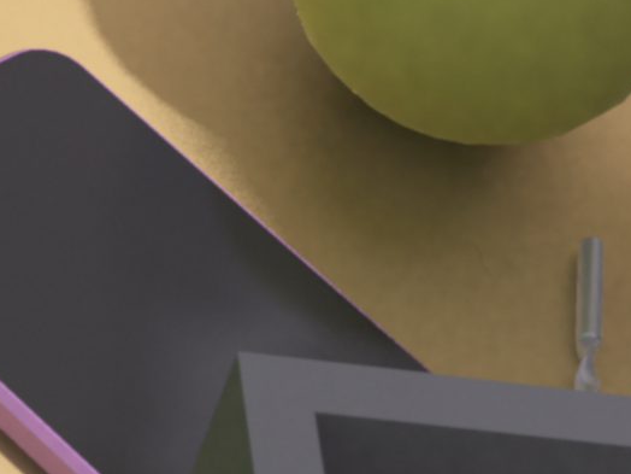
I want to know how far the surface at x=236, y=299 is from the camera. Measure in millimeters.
655 mm
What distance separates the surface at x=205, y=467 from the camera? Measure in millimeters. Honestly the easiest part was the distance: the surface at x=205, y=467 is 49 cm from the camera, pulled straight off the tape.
490 mm
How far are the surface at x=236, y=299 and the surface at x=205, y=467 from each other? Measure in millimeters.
163 mm
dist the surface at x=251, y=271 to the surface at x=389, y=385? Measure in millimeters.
175 mm
